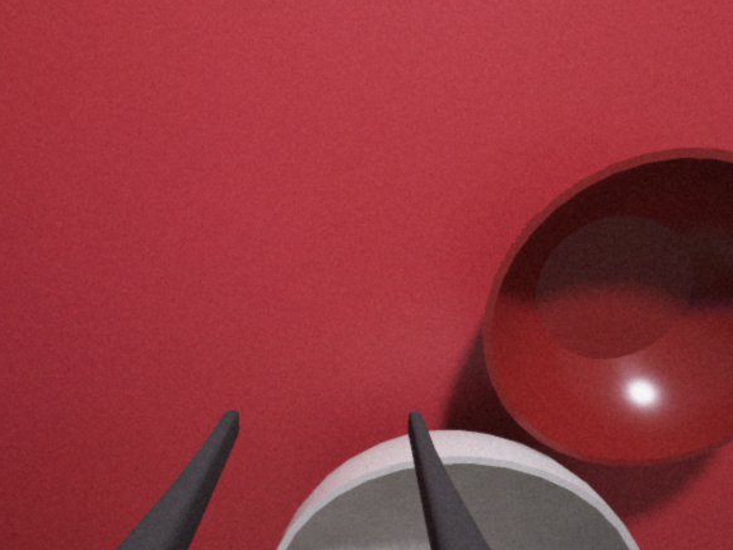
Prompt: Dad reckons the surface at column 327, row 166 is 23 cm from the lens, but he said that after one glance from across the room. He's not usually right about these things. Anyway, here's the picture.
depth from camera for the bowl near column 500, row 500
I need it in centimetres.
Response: 23.6 cm

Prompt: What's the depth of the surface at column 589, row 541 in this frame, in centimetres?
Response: 21.3 cm

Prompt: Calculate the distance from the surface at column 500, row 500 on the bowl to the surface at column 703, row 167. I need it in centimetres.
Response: 16.7 cm

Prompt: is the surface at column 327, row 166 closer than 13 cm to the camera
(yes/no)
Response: No

